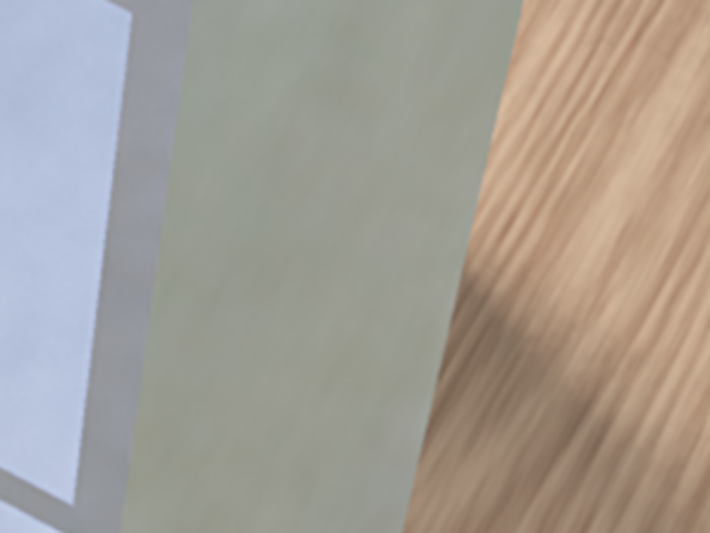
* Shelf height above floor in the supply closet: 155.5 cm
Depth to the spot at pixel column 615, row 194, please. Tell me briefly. The depth is 127.2 cm.
